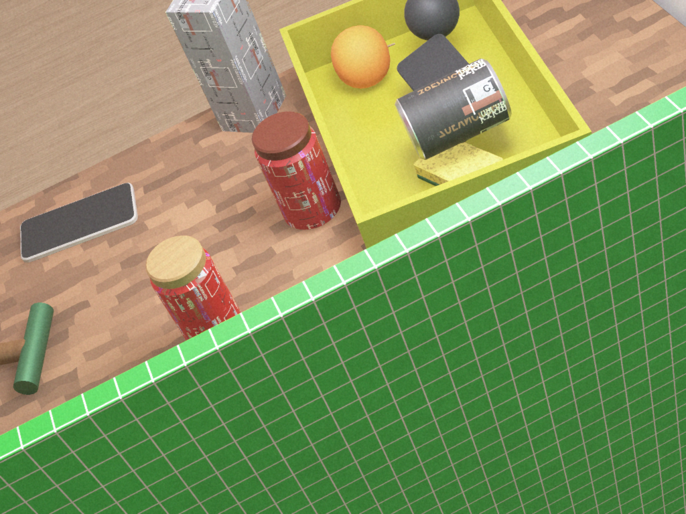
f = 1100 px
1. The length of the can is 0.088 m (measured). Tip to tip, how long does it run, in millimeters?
88
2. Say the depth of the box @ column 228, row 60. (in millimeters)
1035
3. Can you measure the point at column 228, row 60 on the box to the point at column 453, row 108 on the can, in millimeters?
237
